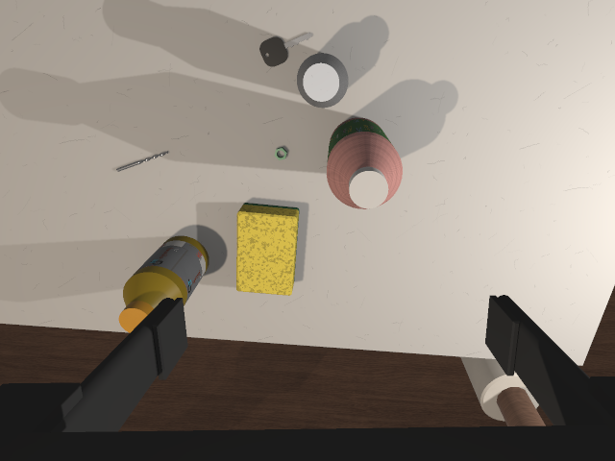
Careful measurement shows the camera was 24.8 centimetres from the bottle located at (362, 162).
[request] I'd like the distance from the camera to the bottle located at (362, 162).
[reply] 24.8 centimetres
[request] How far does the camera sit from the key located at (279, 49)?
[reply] 33 centimetres
